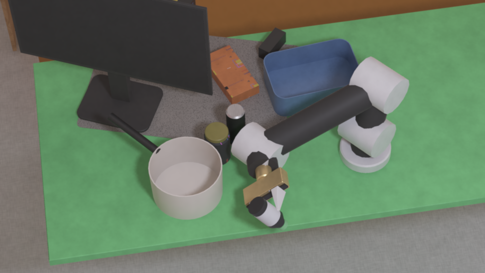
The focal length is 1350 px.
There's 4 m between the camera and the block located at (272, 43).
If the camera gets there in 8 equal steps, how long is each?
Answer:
That comes to 0.5 m.
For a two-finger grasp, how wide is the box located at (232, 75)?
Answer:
0.1 m wide.
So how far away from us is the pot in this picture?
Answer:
The camera is 3.78 m from the pot.
